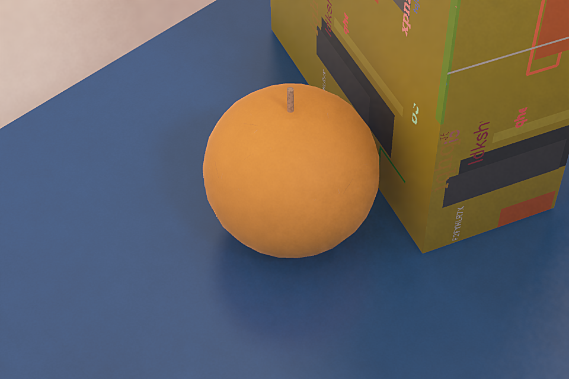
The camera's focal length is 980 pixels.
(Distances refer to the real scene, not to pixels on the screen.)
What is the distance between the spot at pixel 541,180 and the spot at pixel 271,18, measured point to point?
Approximately 16.6 centimeters.
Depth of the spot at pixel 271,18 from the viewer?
Around 48.5 centimeters.
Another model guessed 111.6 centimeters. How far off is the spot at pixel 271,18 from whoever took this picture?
Maybe 48.5 centimeters.
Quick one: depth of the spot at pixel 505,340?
It's 36.2 centimeters away.
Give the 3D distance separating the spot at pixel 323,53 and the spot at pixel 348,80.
Looks like 2.5 centimeters.
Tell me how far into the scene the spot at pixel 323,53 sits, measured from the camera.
I'd estimate 42.9 centimeters.
